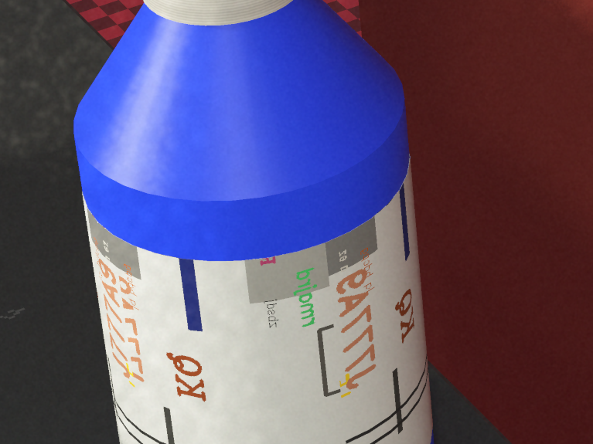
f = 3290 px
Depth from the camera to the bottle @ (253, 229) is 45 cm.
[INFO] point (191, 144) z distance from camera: 45 cm
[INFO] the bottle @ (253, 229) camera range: 45 cm
